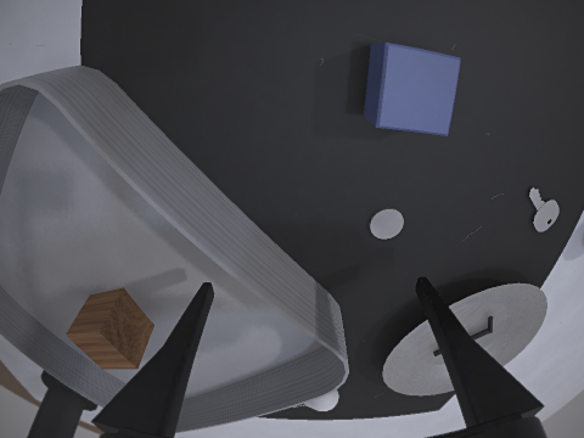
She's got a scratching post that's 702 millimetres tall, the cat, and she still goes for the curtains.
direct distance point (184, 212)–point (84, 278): 132 millimetres
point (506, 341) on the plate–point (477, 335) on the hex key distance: 42 millimetres
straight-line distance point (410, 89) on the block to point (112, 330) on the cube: 202 millimetres
